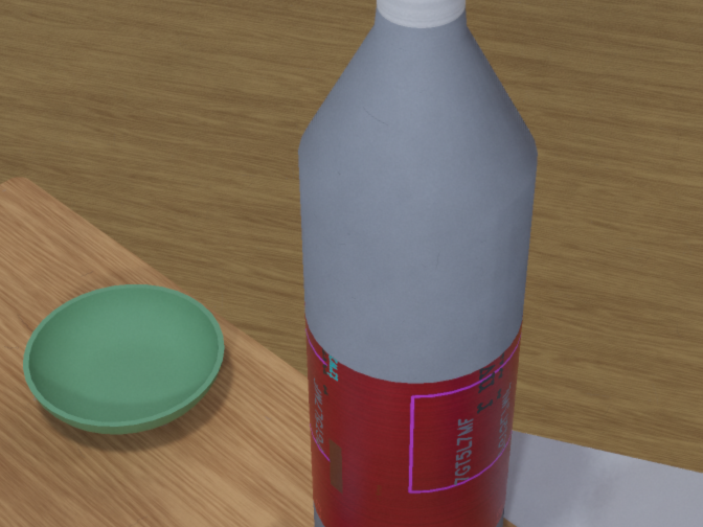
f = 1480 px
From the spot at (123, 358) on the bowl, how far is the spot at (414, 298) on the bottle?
11.6 inches.
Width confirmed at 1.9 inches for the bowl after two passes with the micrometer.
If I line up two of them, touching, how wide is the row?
3.8 inches.
